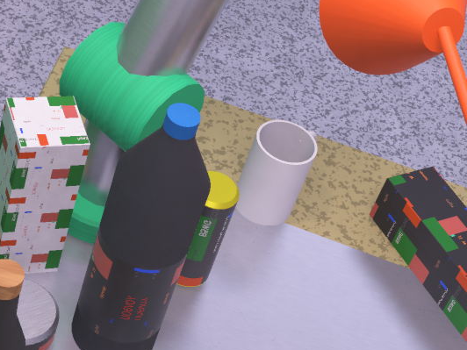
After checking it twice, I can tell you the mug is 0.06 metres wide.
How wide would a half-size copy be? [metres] 0.03 metres
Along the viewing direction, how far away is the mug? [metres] 1.28 metres
